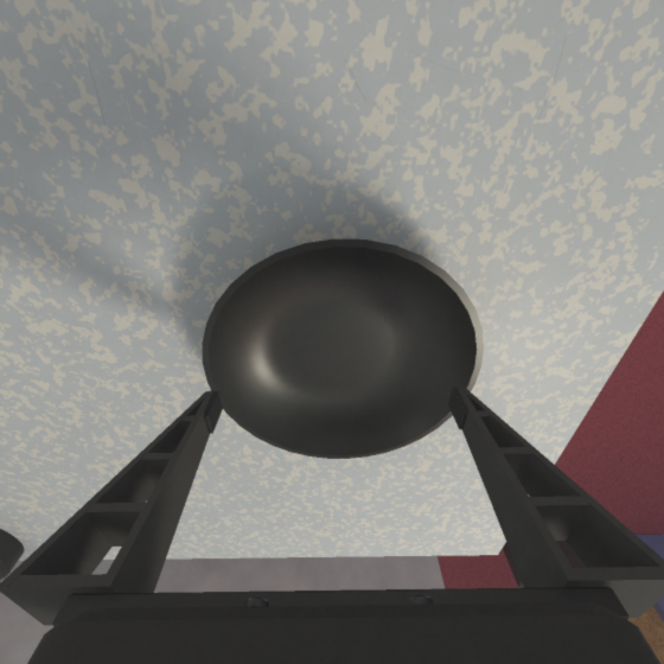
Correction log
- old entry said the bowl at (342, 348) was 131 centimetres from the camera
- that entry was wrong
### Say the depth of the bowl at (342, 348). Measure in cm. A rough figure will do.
17

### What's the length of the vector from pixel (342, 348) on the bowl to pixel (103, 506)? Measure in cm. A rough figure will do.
11

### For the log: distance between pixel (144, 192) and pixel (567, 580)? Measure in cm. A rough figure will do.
18

